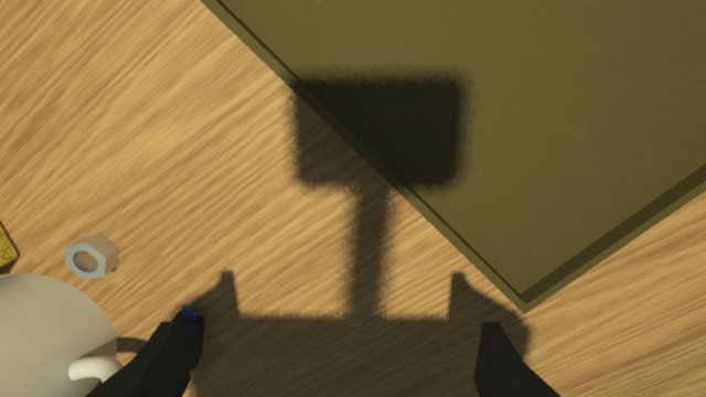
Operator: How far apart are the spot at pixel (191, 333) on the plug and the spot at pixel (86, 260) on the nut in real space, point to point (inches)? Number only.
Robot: 2.5
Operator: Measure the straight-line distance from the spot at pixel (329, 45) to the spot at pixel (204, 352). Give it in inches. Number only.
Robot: 7.1
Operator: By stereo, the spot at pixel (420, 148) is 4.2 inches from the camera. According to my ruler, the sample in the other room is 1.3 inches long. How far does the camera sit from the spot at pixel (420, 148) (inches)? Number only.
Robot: 4.2
